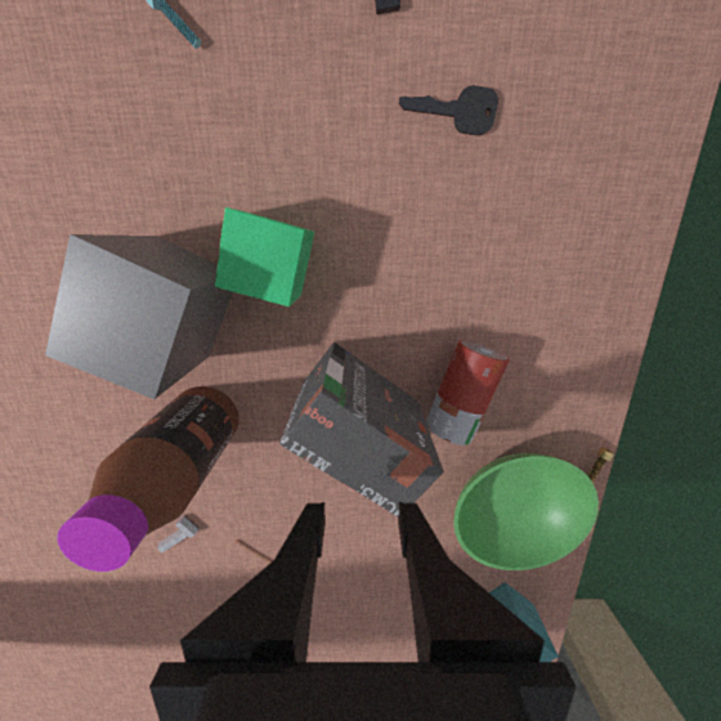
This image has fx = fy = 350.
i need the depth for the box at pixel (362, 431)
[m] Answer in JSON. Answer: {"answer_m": 0.165}
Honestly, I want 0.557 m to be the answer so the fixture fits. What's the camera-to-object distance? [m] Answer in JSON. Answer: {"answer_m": 0.165}
